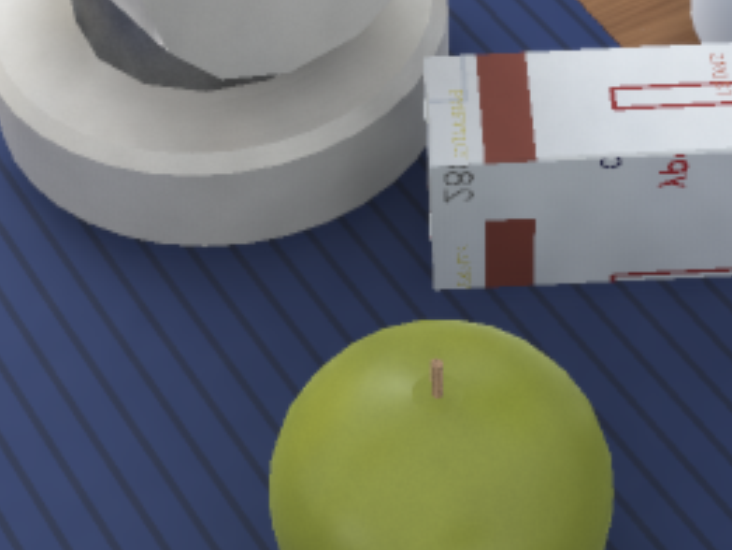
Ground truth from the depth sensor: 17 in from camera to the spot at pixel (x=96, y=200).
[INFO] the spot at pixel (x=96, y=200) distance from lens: 17 in
